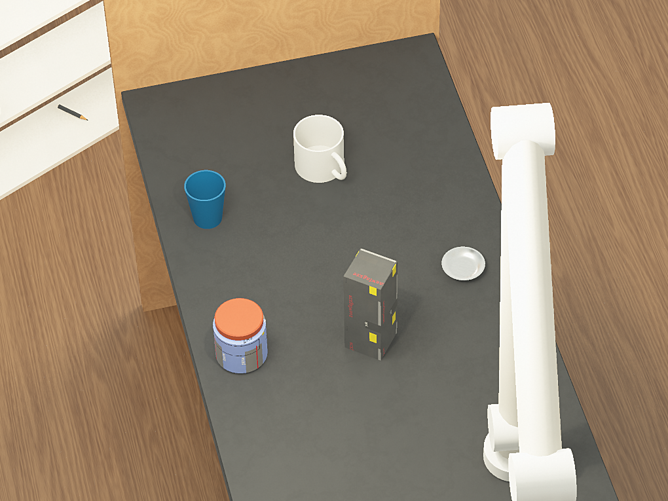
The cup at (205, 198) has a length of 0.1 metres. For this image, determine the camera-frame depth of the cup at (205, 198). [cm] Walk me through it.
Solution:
True size ≈ 10.0 cm (from the question)
Edge pixels: (204, 170), (204, 228)
Size in the image = 228 − 170 = 58 px
Focal length ≈ 2330 px
Distance = focal length × true size / size in the image = 2330 × 10.0 / 58 = 401.7 cm
